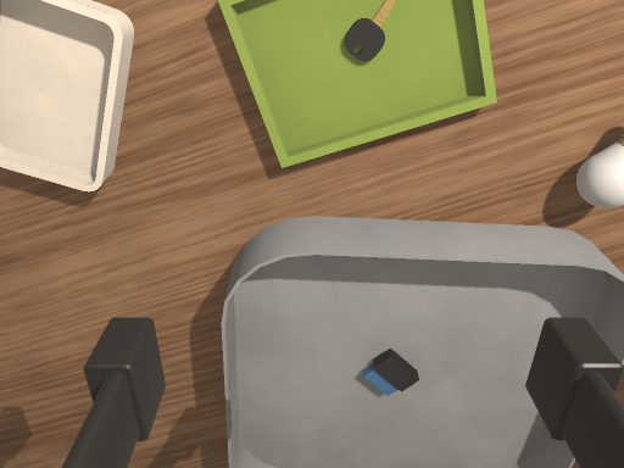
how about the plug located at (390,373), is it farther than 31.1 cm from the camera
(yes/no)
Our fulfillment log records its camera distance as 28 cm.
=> No
